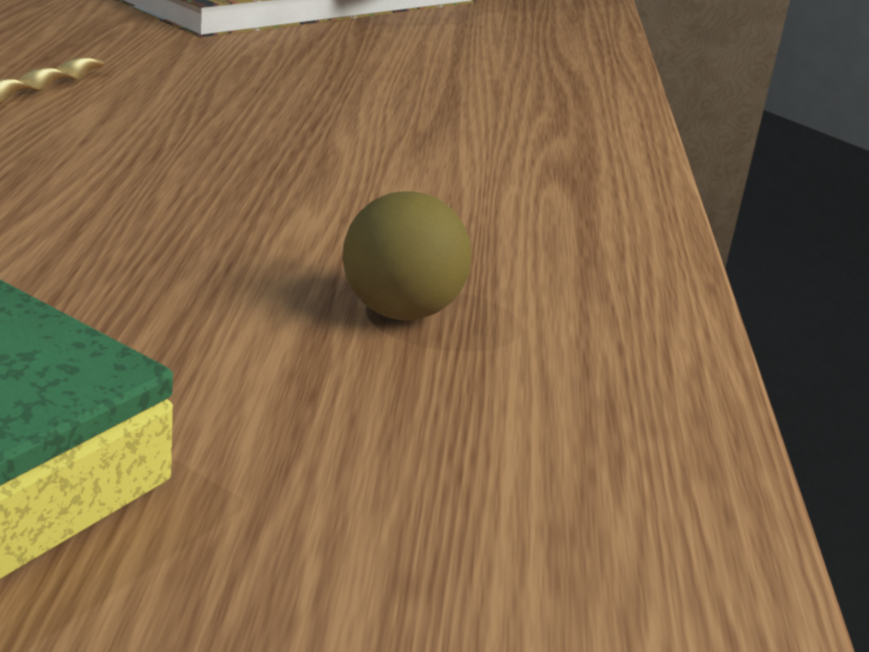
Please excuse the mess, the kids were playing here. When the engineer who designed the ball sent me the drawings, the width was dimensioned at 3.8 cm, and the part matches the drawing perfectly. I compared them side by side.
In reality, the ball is 3.8 cm wide.
